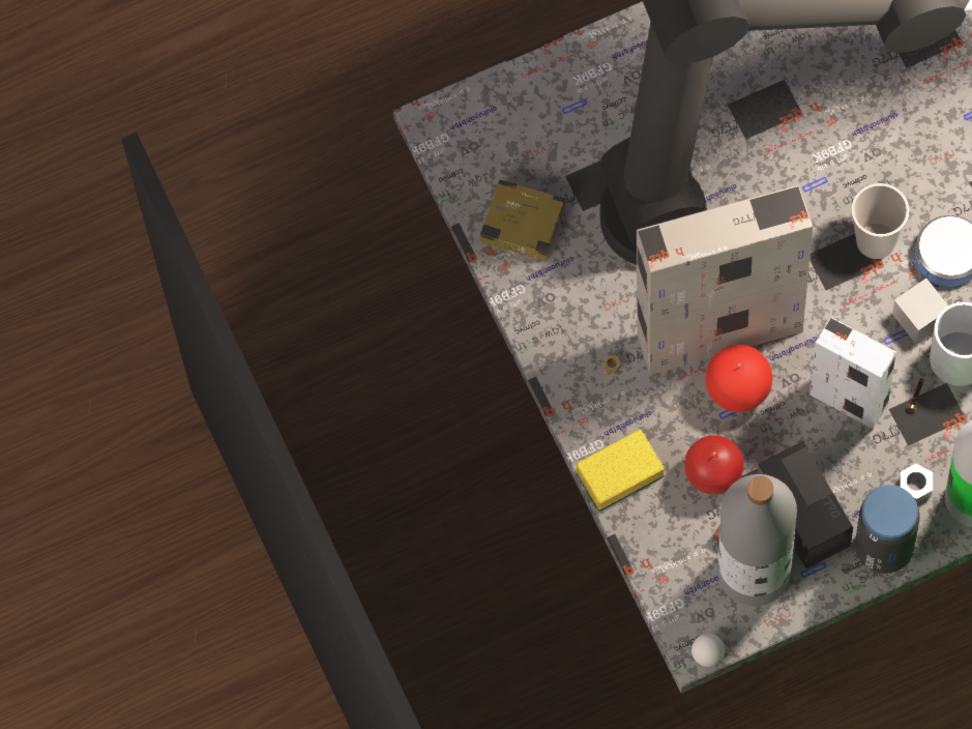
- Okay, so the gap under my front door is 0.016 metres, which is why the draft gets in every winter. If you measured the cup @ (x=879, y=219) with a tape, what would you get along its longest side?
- It's 0.1 metres long.
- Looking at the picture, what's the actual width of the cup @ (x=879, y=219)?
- I'd say 0.07 metres.
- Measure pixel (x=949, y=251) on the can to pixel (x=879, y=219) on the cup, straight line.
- I'd say 0.1 metres.
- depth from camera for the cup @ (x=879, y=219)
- It's 5.52 metres away.
